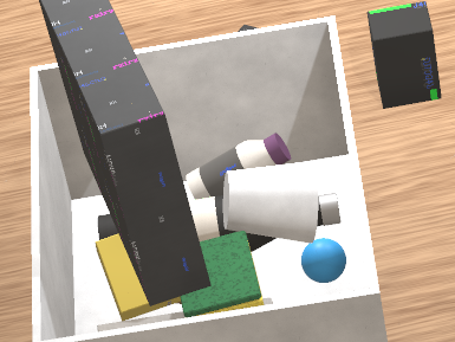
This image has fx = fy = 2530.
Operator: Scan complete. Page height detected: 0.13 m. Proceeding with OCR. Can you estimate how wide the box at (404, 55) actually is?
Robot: 0.06 m
